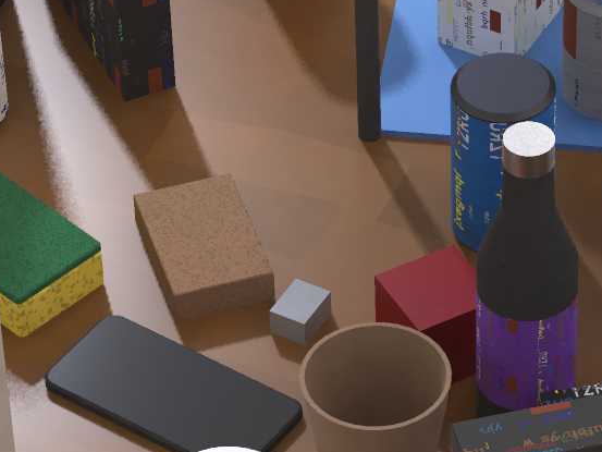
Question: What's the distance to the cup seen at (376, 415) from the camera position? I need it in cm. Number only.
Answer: 233

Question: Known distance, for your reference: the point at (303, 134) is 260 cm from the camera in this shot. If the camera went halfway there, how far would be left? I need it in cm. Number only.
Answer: 130

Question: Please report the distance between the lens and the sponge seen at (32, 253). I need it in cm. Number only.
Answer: 247

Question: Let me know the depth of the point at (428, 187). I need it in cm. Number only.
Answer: 256

